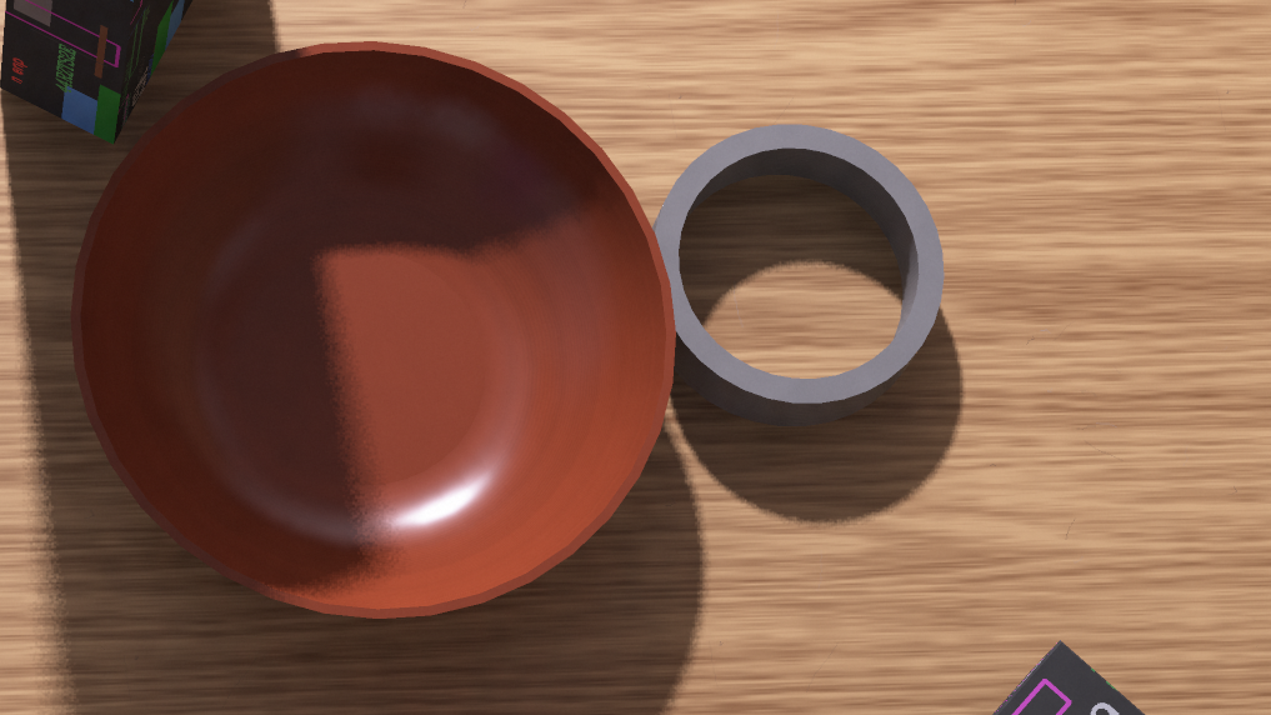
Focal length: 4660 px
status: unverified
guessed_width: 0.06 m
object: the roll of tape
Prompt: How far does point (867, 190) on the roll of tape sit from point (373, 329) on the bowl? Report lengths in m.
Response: 0.16

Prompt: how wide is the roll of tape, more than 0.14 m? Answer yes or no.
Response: No.

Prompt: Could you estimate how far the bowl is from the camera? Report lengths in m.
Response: 1.45

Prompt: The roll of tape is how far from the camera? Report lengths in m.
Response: 1.47

